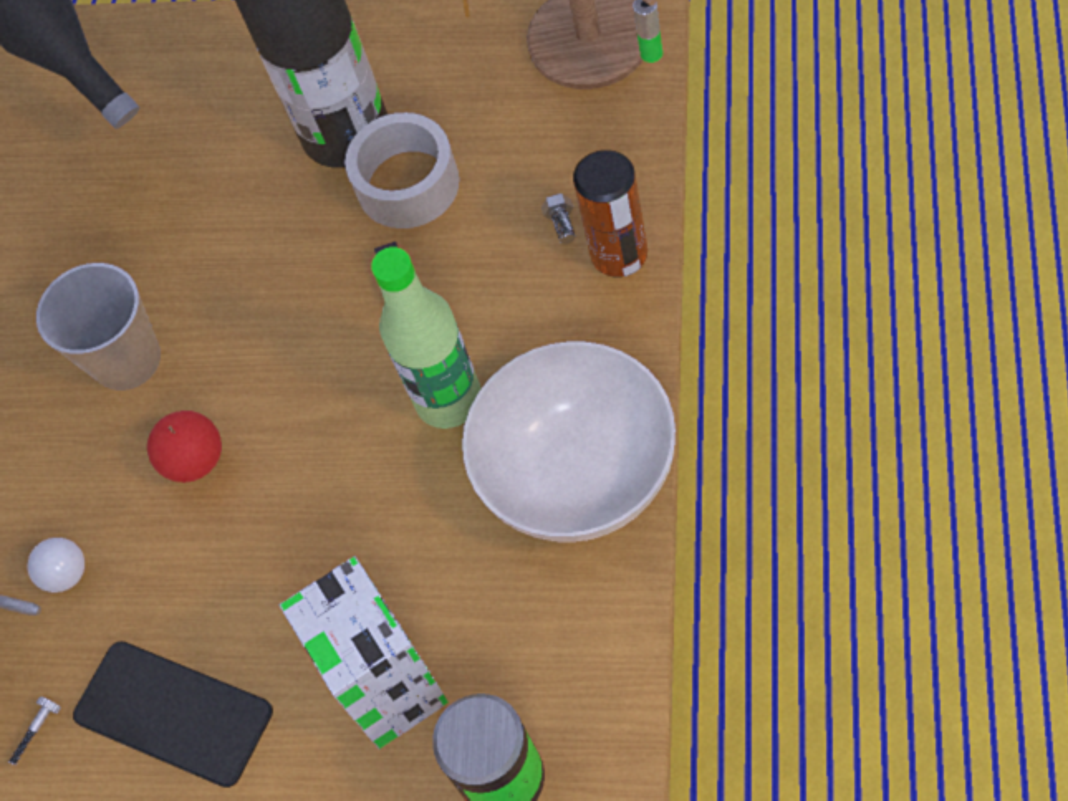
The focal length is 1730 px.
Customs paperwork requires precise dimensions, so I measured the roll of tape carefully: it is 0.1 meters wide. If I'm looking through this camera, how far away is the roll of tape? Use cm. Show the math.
Actual size = 10.0 cm (as stated)
Edge pixels: (353, 186), (451, 154)
Size in the image = √((451 − 353)² + (186 − 154)²) = 103 px
Depth = focal length × actual size / size in the image = 1730 × 10.0 / 103 = 168.0 cm
